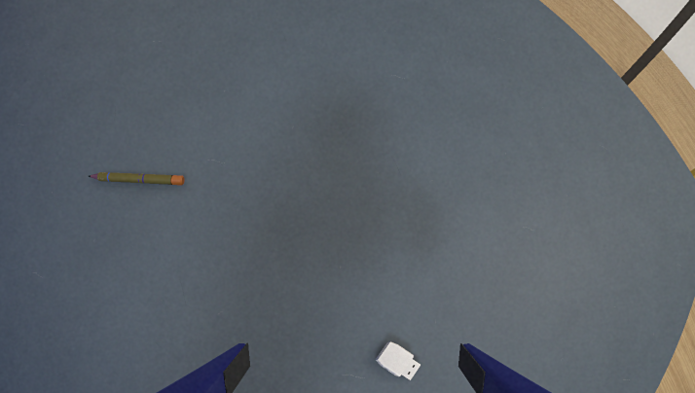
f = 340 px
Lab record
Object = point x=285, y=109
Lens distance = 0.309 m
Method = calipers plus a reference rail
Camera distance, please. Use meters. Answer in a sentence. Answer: The stated value is 0.309 m.
